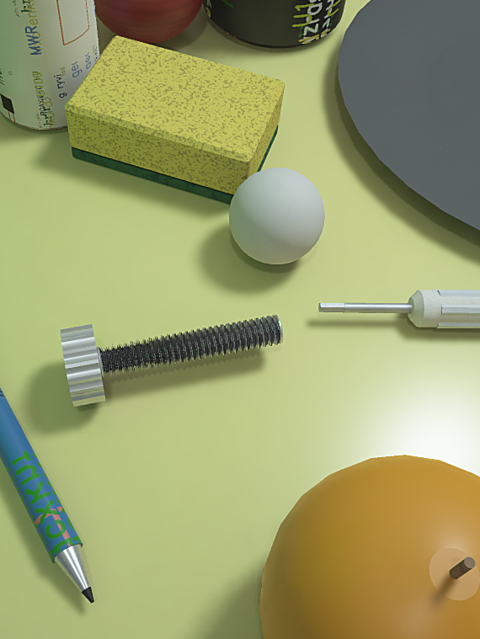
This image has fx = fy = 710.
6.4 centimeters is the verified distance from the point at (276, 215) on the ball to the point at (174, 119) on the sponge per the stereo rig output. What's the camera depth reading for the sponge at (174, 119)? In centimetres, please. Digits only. 28.1
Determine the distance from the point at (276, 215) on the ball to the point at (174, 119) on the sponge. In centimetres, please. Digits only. 6.4
